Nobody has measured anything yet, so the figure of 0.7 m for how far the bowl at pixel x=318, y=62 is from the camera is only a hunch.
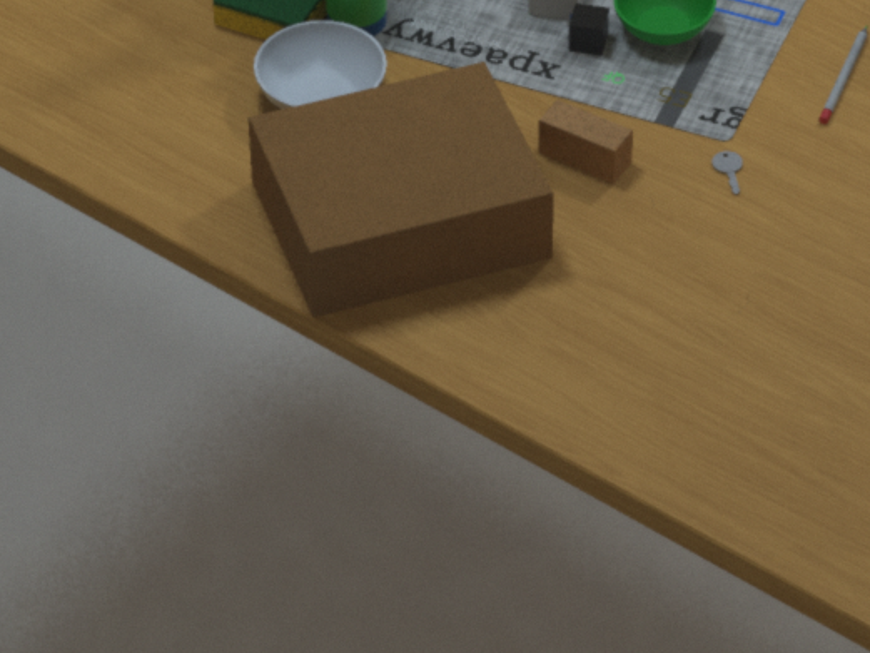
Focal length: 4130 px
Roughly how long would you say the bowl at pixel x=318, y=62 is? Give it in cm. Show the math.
Distance ~ 359.5 cm
Opposite edges: (256, 74), (380, 45)
Size in pixels = sqrt((380 - 256)**2 + (74 - 45)**2) = 127 px
Real size = distance * size in pixels / focal length = 359.5 * 127 / 4130 = 11.1 cm
